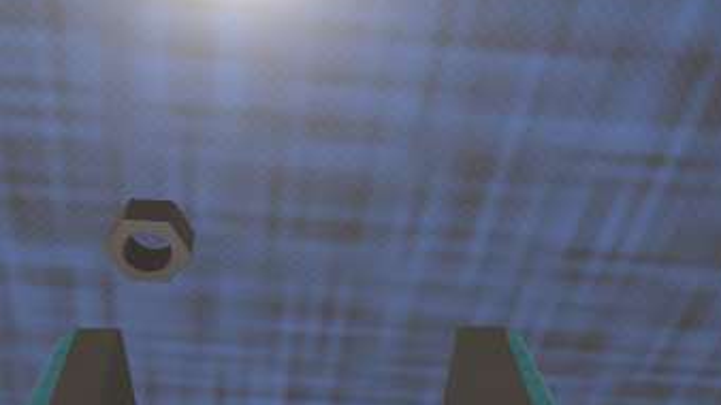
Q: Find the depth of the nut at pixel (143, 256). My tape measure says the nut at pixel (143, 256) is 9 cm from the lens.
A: 9 cm.
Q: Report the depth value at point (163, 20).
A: Approximately 7.6 cm.
